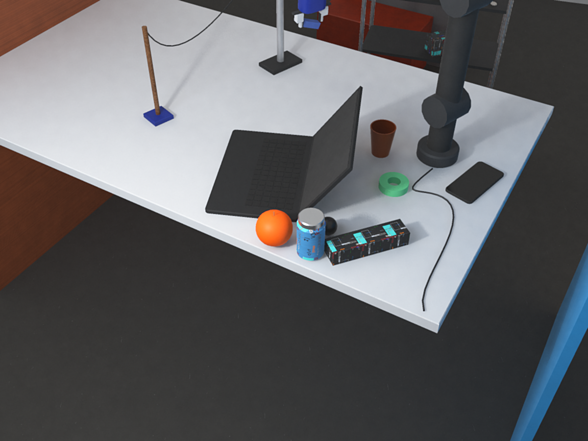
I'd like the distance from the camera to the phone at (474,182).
approximately 1.6 metres
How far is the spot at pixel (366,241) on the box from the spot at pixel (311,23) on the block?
approximately 0.8 metres
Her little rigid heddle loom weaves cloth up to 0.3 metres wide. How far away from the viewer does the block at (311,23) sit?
approximately 1.9 metres
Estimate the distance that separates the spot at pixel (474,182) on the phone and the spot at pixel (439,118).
approximately 0.2 metres
